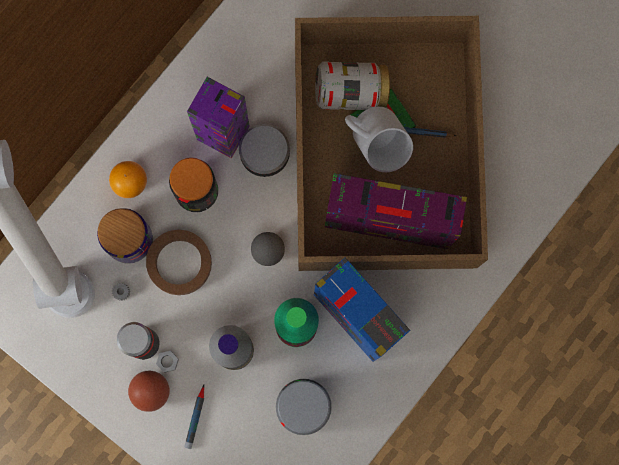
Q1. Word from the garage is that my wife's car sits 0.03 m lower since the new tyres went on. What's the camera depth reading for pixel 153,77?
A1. Somewhere near 2.72 m.

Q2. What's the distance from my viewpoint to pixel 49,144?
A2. About 2.5 m.

